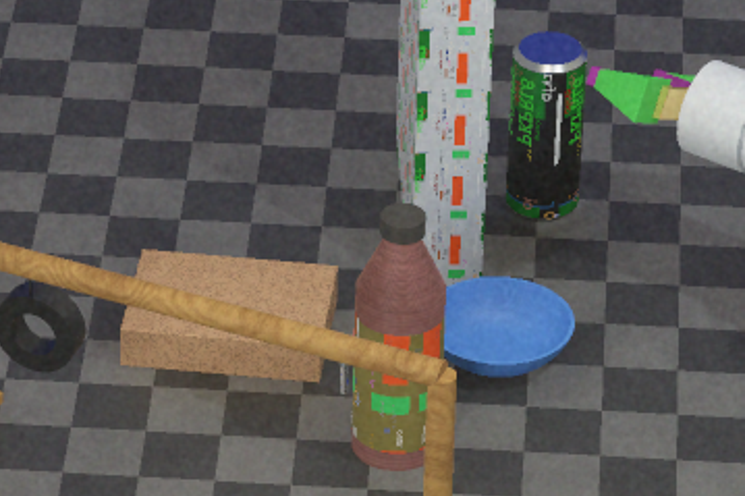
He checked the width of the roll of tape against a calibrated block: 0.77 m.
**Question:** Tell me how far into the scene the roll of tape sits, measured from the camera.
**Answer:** ~3.17 m.

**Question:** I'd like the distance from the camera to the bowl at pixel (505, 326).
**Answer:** ~3.37 m.

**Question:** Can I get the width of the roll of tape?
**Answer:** Roughly 0.06 m. The 0.77 m figure must have the wrong number or unit.

